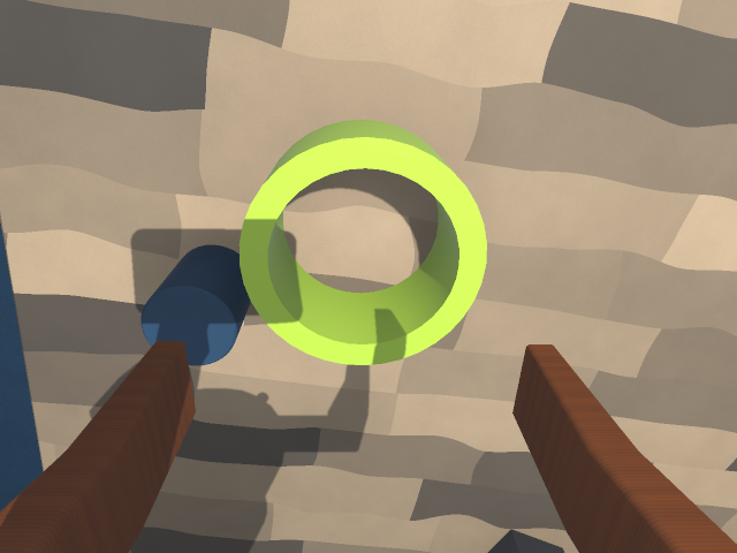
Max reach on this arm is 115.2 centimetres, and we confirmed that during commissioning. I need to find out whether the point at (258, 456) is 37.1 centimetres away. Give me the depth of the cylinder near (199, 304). The depth is 19.2 centimetres.
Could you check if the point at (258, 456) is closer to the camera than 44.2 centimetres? Yes.
